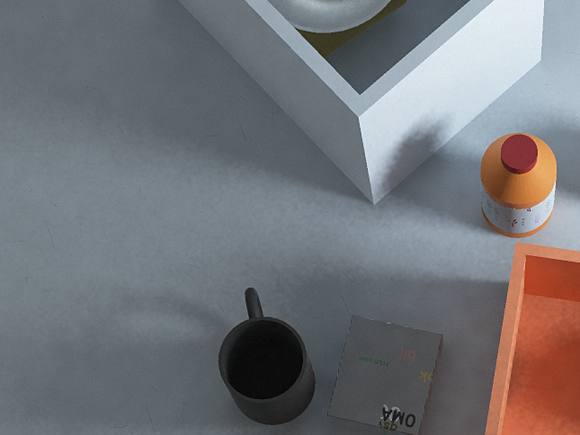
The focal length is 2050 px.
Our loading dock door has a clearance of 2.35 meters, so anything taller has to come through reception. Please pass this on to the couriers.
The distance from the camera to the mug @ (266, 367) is 1.77 meters.
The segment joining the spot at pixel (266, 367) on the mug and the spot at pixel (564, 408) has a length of 0.26 meters.
